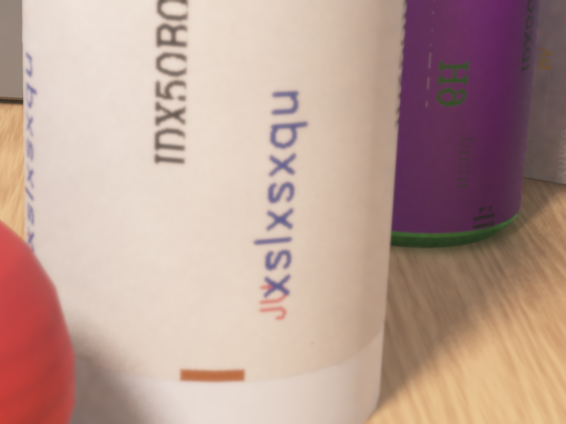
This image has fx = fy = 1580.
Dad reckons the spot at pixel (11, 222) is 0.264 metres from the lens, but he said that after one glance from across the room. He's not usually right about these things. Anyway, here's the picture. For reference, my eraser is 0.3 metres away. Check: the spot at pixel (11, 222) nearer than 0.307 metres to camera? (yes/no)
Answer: no
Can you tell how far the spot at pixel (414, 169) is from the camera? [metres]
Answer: About 0.352 metres from the camera.
